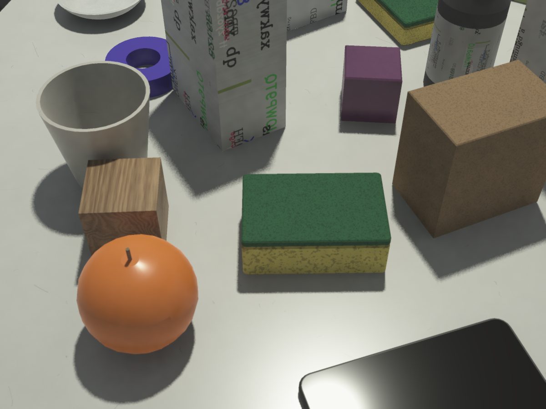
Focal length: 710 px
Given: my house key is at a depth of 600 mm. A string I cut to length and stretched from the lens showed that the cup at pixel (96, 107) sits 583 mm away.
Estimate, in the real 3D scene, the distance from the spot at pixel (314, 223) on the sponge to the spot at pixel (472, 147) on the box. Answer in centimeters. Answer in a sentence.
The 3D distance between the spot at pixel (314, 223) on the sponge and the spot at pixel (472, 147) on the box comes to 11.9 cm.
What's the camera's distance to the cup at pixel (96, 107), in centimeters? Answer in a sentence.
The camera sees the cup at pixel (96, 107) at a depth of 58.3 cm.
